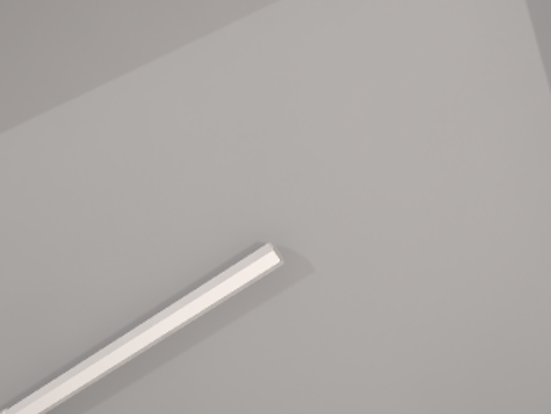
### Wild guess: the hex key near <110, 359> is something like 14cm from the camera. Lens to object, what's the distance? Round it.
The hex key near <110, 359> is at a depth of 10cm.

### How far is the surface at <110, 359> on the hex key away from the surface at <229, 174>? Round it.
The segment joining the surface at <110, 359> on the hex key and the surface at <229, 174> has a length of 4cm.

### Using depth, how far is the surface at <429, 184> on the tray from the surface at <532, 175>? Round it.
The direct distance between the surface at <429, 184> on the tray and the surface at <532, 175> works out to 2cm.

